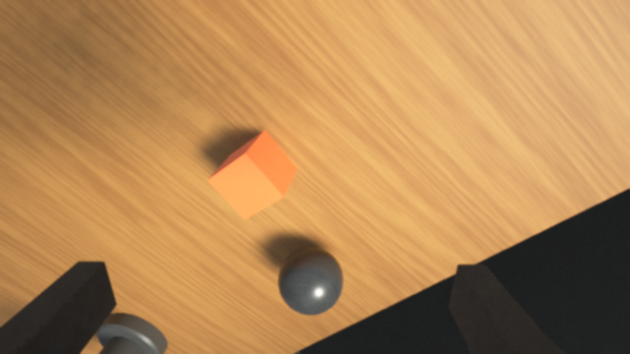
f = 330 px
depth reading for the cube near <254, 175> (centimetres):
23
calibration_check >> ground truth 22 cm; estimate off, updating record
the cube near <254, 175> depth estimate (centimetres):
22
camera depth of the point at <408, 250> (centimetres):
28
